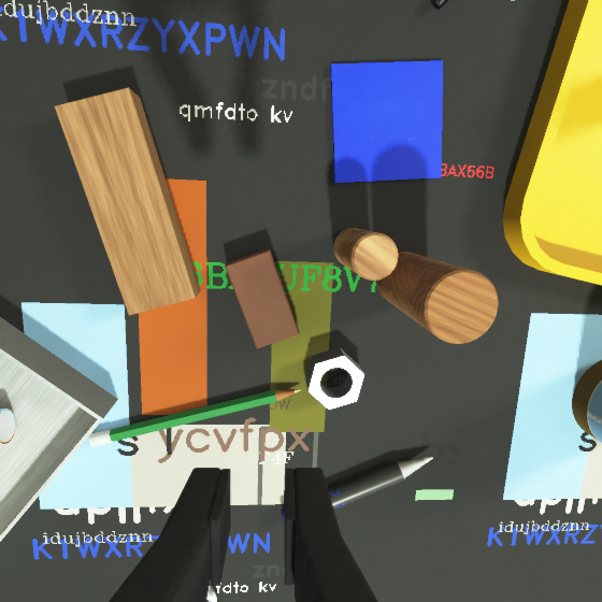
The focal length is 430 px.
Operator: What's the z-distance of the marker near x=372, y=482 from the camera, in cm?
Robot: About 29.3 centimetres
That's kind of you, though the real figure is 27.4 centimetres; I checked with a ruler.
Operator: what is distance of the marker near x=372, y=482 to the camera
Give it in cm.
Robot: 27.4 centimetres
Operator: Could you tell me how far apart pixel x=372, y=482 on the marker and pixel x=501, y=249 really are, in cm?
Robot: About 16.5 centimetres
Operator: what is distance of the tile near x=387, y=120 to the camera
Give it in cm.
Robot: About 23.8 centimetres
